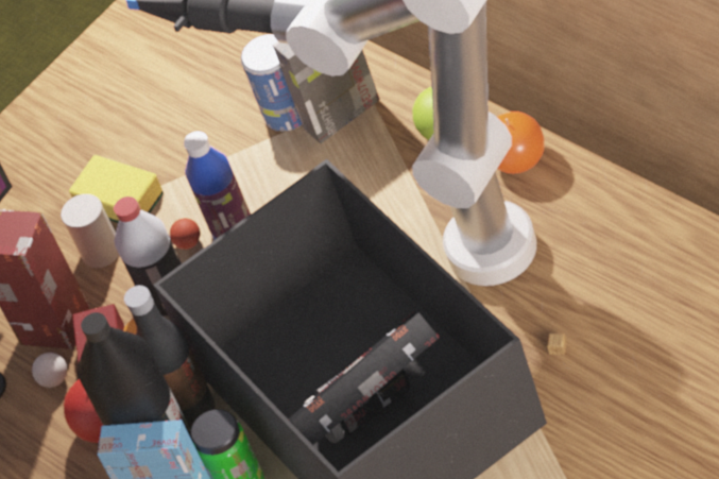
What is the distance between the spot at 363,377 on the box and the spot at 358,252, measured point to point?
roughly 29 cm
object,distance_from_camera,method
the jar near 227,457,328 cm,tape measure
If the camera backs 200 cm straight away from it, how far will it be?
528 cm
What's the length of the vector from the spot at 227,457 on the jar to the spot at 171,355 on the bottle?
roughly 15 cm
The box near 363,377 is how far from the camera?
roughly 329 cm
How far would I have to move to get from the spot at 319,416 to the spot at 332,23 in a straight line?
roughly 45 cm
